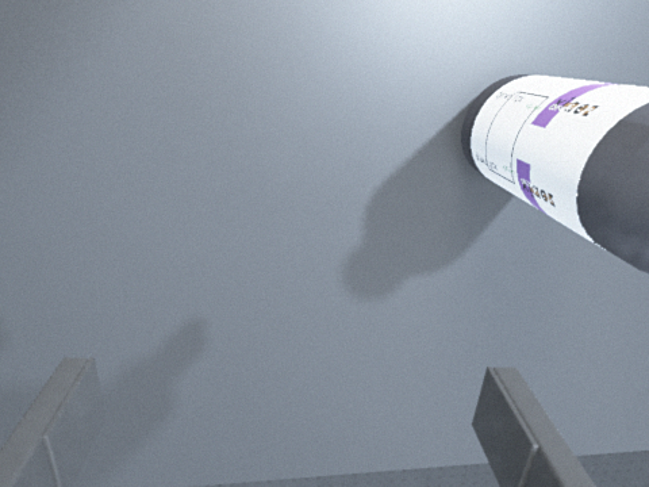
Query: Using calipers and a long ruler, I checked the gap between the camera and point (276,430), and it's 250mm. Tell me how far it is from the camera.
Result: 250mm.
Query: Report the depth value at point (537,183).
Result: 143mm.
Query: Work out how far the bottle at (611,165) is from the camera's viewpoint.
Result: 112mm.
